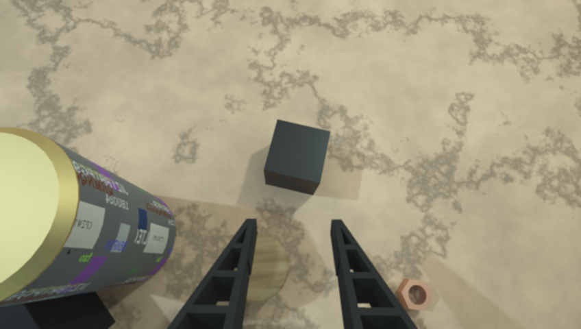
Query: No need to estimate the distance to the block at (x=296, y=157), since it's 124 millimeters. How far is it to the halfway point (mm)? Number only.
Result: 62
